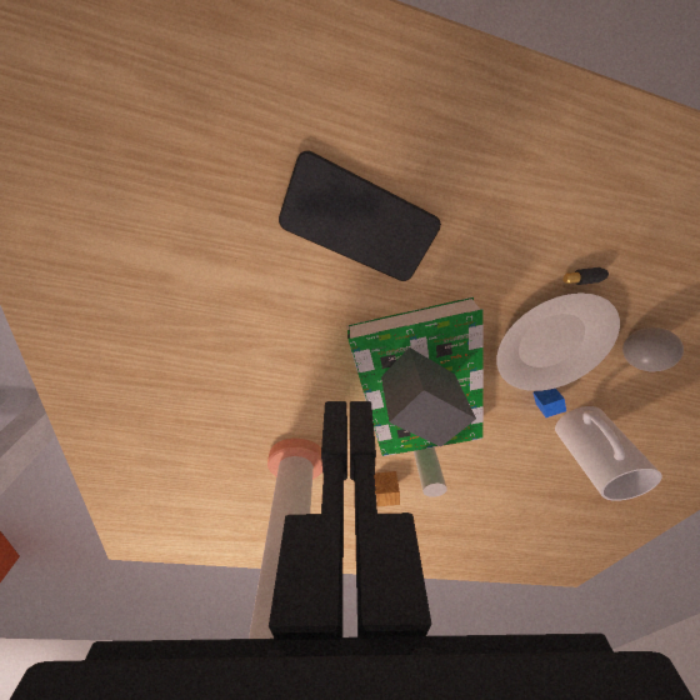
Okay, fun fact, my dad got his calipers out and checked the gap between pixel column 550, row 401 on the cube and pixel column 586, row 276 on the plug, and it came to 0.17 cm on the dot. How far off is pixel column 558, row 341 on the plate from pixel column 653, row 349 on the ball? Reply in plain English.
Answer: Straight line: 0.092 m.
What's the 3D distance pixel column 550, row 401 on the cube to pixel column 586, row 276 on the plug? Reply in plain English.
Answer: It looks closer to 0.175 m, so I'd double-check that 0.17 cm.
